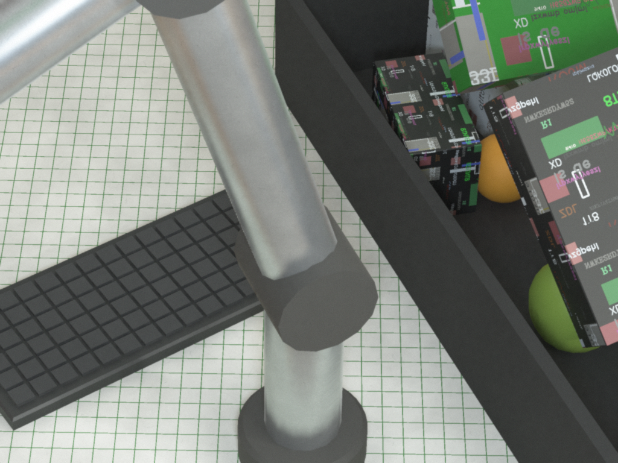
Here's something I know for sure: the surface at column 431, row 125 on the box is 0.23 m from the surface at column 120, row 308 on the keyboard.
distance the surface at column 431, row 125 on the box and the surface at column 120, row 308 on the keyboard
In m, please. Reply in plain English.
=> The Euclidean distance from the surface at column 431, row 125 on the box to the surface at column 120, row 308 on the keyboard measures 0.23 m.
